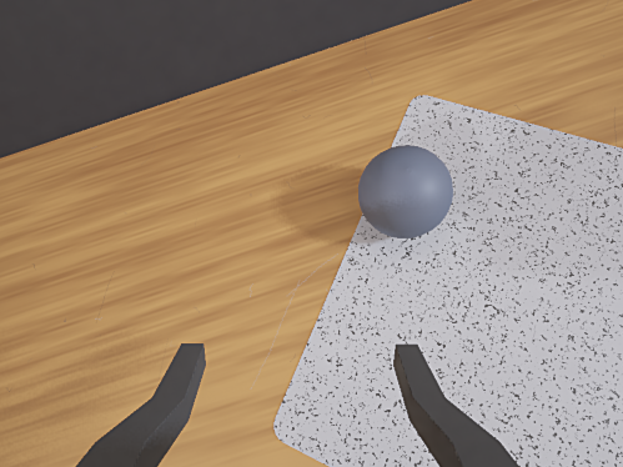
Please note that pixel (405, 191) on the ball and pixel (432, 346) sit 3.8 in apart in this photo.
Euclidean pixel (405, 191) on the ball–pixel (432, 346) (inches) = 3.8
